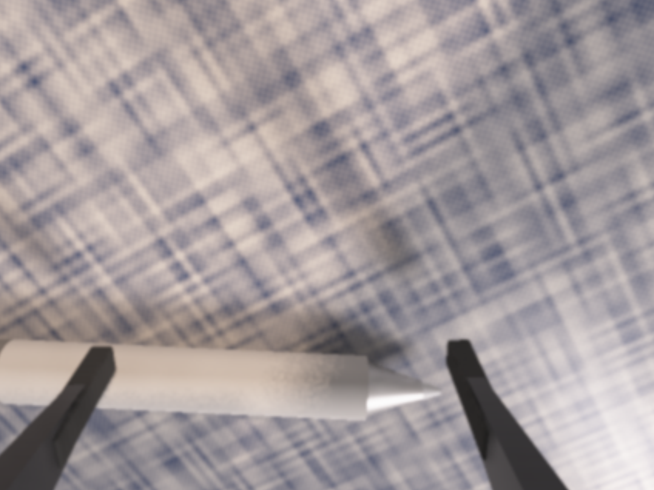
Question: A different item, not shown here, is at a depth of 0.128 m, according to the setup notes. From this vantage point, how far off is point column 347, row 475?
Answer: approx. 0.186 m

